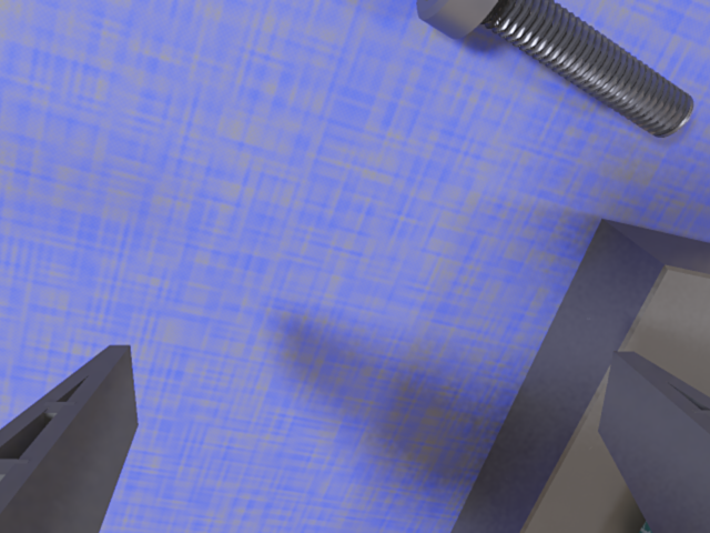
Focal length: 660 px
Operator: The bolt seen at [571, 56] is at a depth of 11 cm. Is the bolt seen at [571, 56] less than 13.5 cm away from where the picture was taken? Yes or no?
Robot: yes
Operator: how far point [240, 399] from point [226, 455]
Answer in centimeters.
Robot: I get 1.6 cm.
